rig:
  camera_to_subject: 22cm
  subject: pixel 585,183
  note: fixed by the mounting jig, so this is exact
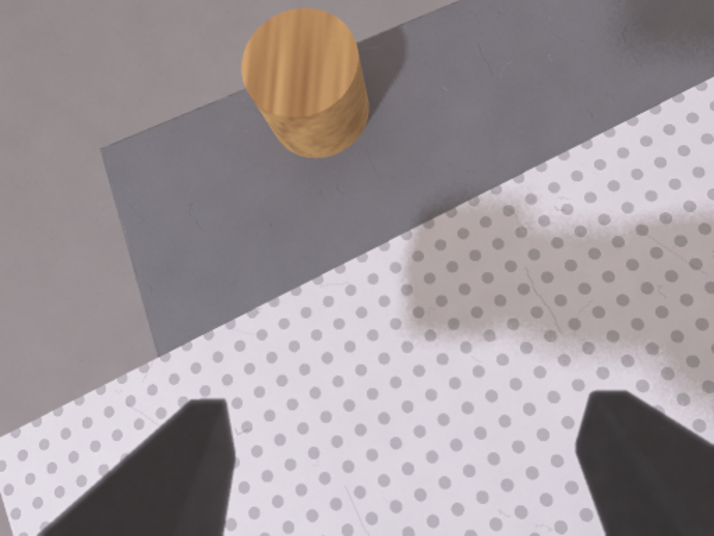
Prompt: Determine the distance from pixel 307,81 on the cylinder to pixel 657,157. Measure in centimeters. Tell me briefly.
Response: I get 14.5 centimeters.

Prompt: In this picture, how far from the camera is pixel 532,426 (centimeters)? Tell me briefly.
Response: Depth: 20.6 centimeters.

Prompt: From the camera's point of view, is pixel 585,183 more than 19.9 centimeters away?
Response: Yes

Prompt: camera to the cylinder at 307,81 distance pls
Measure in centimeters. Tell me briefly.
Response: 20 centimeters from the camera.

